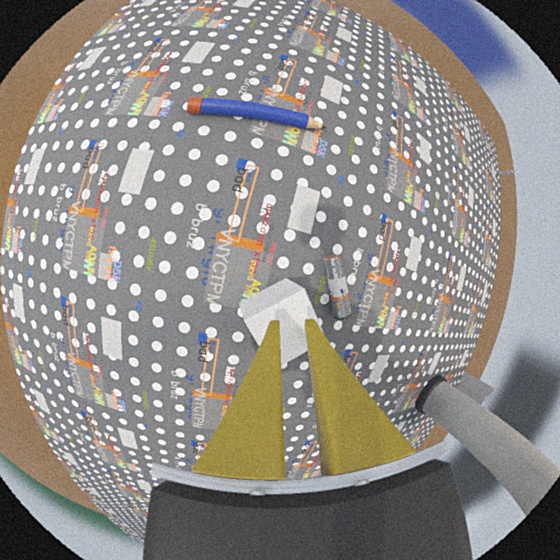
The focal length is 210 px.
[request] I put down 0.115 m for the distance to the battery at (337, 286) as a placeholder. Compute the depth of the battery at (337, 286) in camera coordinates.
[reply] I'd estimate 0.199 m.
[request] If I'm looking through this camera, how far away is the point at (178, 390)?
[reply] The depth is 0.192 m.
